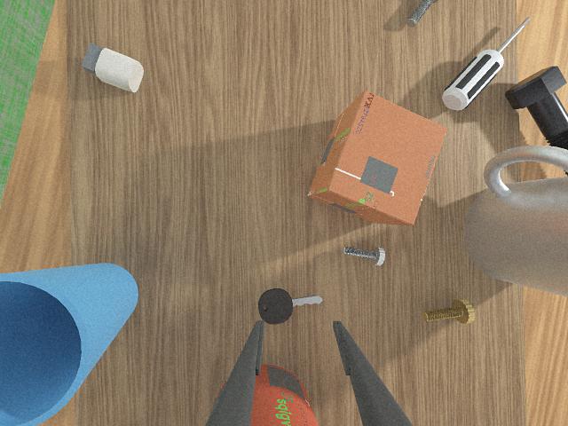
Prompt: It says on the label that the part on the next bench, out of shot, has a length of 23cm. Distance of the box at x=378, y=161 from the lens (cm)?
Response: 17.7cm.

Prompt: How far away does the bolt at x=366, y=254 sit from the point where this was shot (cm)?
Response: 22.3cm.

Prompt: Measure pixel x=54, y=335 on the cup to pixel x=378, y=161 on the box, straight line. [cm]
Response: 22.6cm.

